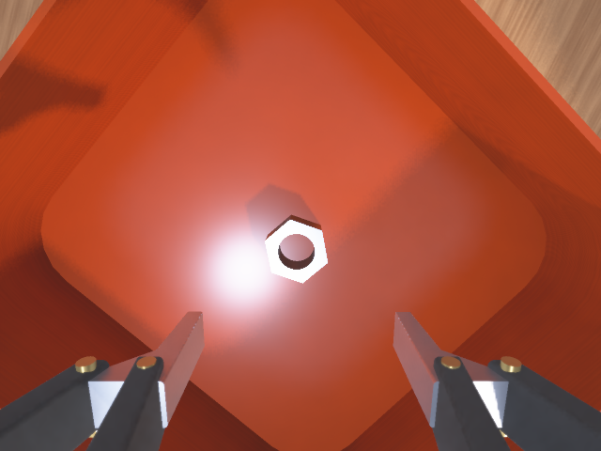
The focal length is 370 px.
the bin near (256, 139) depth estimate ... 212mm.
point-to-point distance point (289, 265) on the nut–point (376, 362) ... 87mm.
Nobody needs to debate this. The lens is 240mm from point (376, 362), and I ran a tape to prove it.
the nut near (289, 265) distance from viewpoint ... 216mm.
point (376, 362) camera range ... 240mm.
